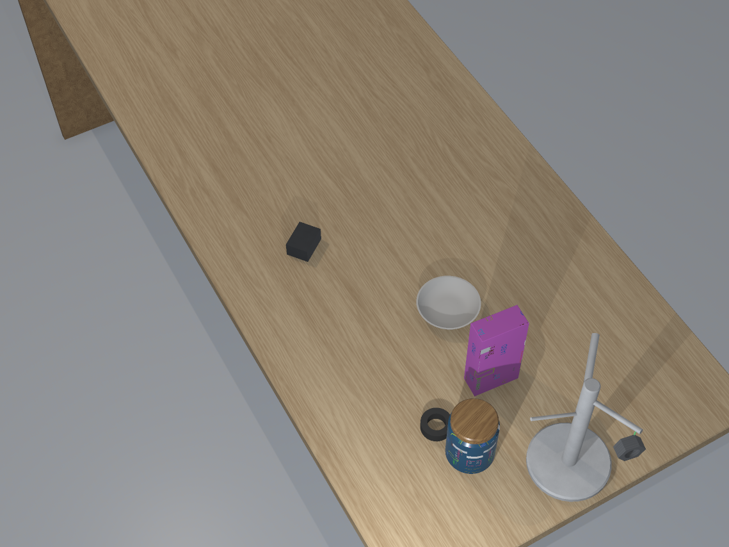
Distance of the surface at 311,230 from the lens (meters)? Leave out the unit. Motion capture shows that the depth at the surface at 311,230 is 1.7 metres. 1.7
